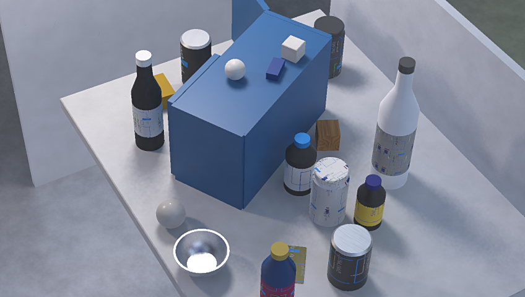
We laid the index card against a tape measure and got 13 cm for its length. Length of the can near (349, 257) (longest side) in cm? Around 13 cm long.
